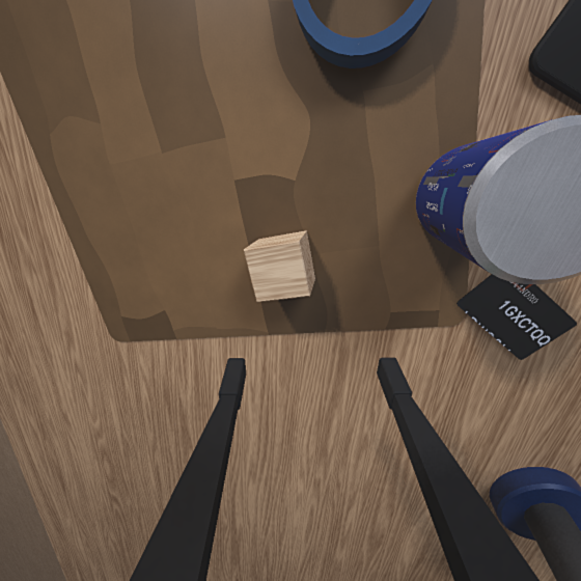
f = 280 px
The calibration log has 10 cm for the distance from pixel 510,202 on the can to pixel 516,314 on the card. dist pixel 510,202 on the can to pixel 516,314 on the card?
10 cm

